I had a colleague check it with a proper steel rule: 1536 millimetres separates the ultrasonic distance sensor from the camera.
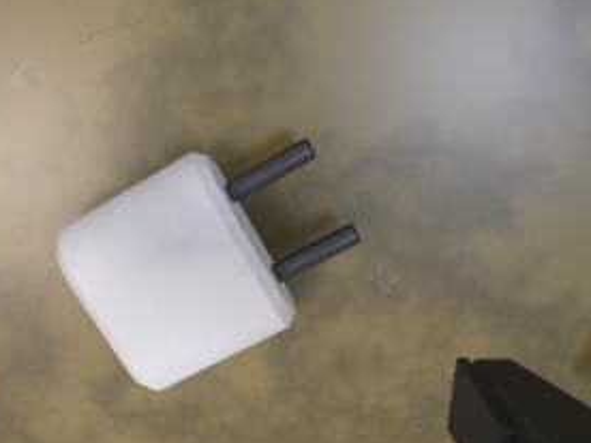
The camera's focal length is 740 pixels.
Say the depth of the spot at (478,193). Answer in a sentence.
Along the camera's viewing axis, the spot at (478,193) is 159 millimetres out.
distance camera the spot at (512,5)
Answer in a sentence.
Seen from the camera, the spot at (512,5) lies at a depth of 150 millimetres.
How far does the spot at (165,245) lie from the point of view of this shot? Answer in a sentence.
The camera sees the spot at (165,245) at a depth of 137 millimetres.
